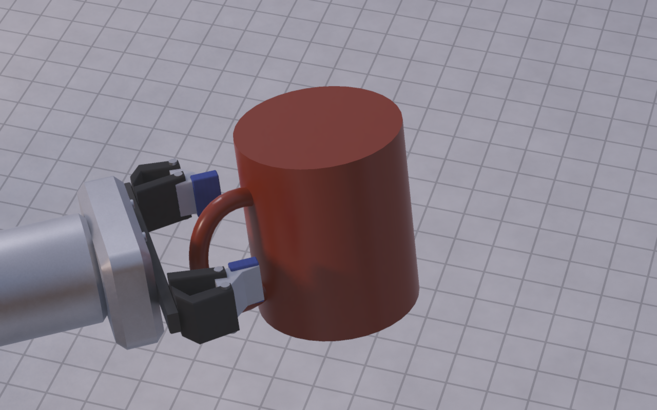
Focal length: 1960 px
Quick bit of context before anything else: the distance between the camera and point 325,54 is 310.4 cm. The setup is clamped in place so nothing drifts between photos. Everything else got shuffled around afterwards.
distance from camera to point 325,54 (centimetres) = 310.4
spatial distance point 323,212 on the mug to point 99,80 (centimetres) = 202.8
